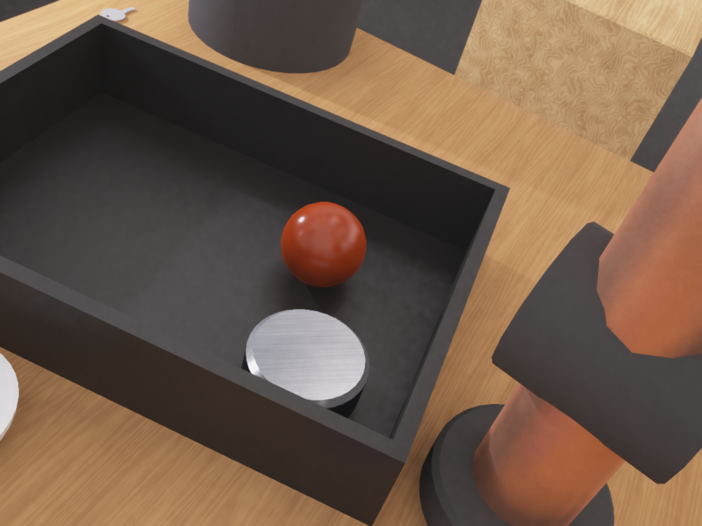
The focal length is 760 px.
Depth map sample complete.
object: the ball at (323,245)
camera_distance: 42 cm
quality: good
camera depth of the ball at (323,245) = 42 cm.
